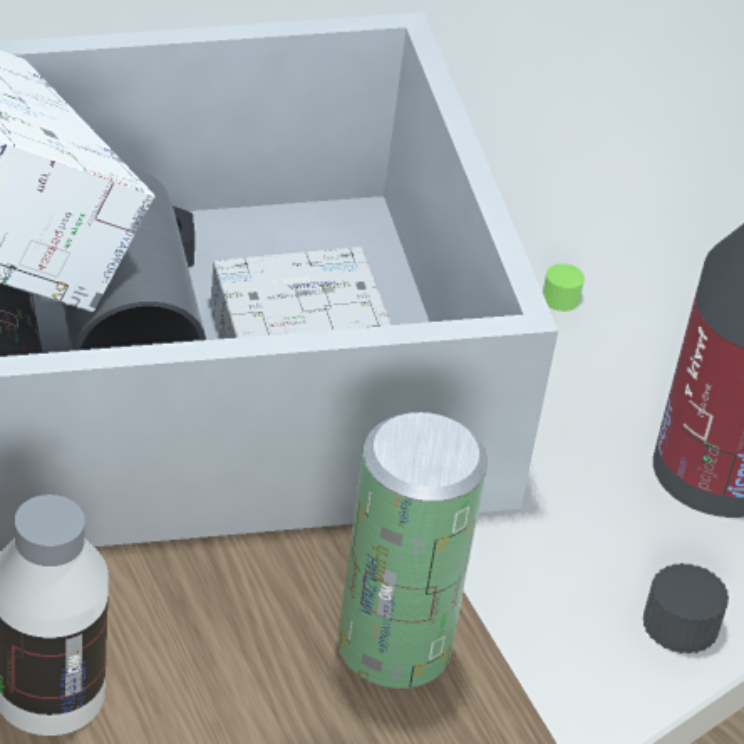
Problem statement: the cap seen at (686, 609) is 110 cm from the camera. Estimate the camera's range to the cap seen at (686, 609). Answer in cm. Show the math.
Distance from the camera = 110.0 cm (your figure)
No estimate is needed, so the answer is 110.0 cm.
